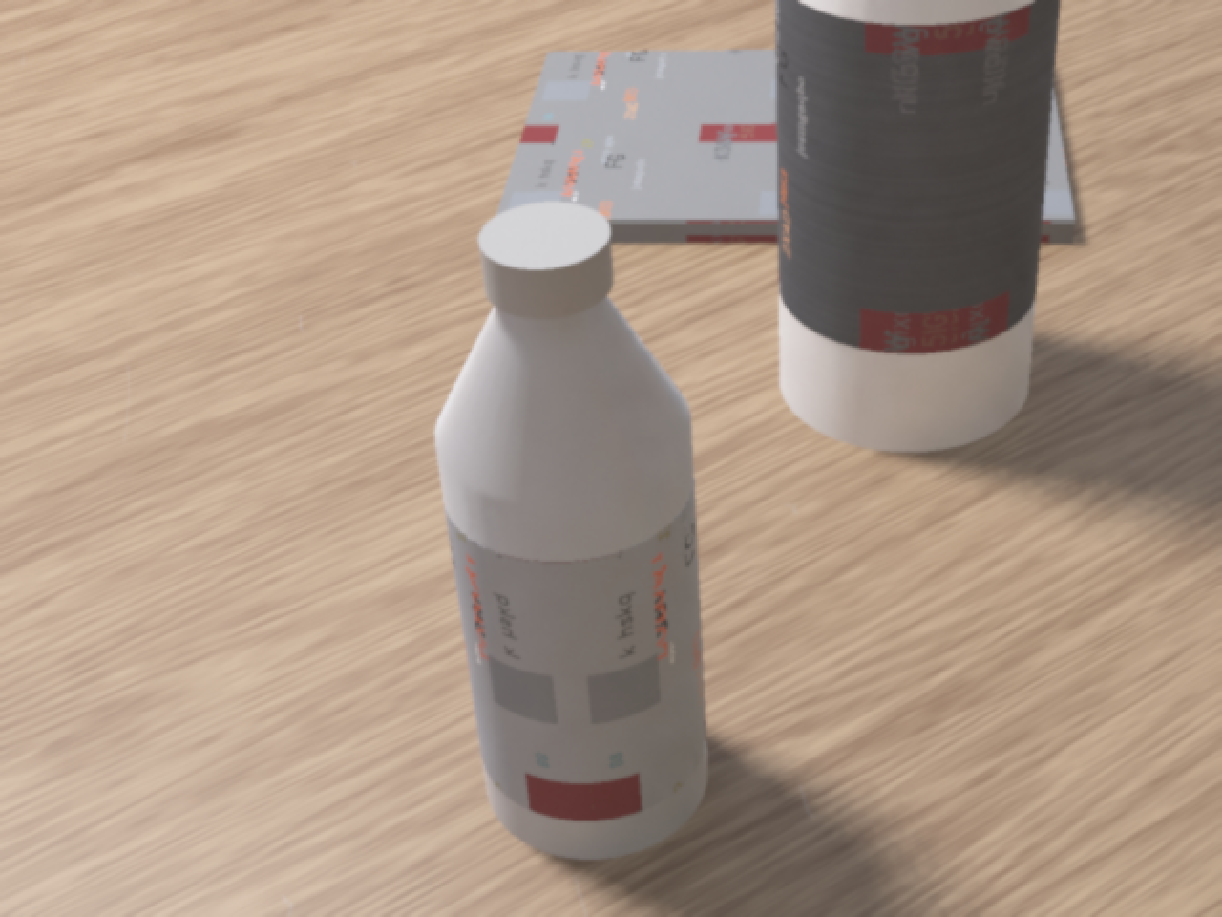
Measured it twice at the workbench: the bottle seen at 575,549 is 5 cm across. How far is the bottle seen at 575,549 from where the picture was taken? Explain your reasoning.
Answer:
Physical size ≈ 5.0 cm (given)
Endpoints: (450, 537), (696, 524)
Apparent size = sqrt((696 - 450)^2 + (537 - 524)^2) = 246 px
Focal length ≈ 1900 px
Distance = focal length * physical size / apparent size = 1900 * 5.0 / 246 = 38.6 cm
